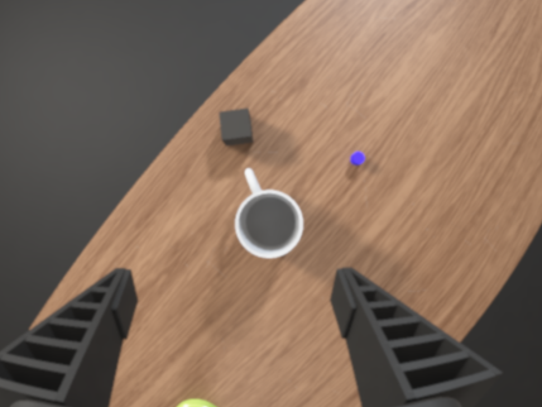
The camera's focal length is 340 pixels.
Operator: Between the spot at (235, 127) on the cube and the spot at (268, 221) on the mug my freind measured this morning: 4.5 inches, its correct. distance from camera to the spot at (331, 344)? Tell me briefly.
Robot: The spot at (331, 344) is at a depth of 15.4 inches.
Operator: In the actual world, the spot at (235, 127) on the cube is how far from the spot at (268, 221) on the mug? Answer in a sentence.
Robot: As the crow flies, the spot at (235, 127) on the cube to the spot at (268, 221) on the mug is 4.5 inches.
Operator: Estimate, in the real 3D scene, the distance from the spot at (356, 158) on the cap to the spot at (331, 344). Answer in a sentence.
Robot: The segment joining the spot at (356, 158) on the cap and the spot at (331, 344) has a length of 8.9 inches.
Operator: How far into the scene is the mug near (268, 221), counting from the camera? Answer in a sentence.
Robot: The range from the camera to the mug near (268, 221) is 15.5 inches.
